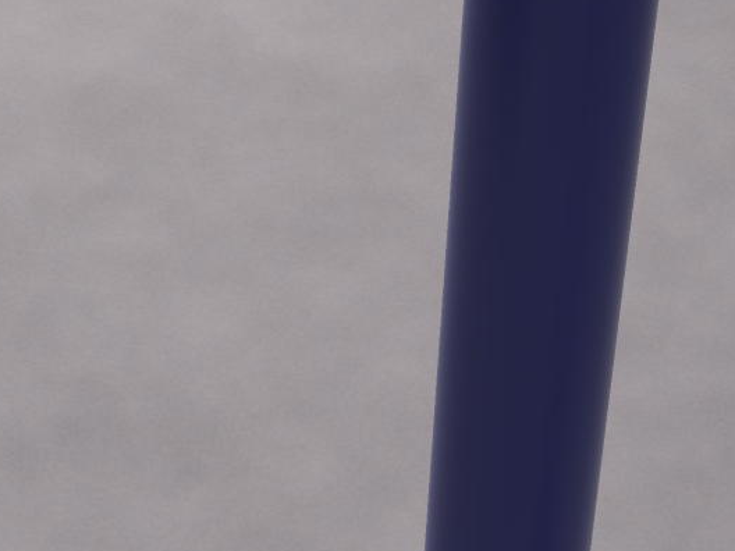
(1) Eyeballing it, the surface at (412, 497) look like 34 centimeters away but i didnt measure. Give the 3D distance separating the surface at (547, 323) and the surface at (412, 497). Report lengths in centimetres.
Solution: 15 centimeters
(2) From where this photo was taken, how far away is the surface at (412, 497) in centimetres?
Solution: 55.8 centimeters
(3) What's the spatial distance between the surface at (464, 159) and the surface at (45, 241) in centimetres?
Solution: 22.1 centimeters
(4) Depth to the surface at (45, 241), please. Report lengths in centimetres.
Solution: 61 centimeters
